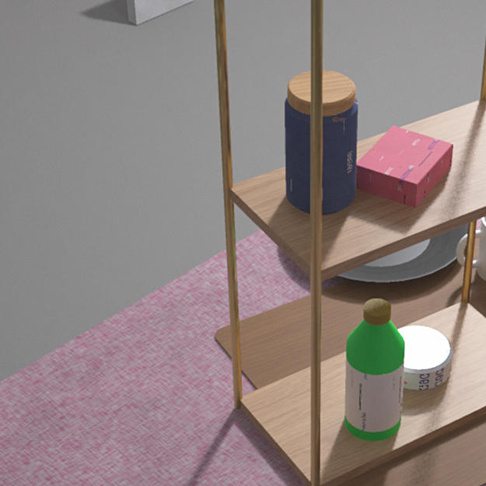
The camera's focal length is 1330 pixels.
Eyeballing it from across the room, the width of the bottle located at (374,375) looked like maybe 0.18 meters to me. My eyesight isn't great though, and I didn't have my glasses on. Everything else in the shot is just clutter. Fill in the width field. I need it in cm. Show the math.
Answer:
Distance from the camera ≈ 146.8 cm
Endpoints: (345, 368), (403, 370)
Apparent size = sqrt((403 - 345)^2 + (370 - 368)^2) = 58 px
True size = distance from the camera * apparent size / focal length = 146.8 * 58 / 1330 = 6.4 cm
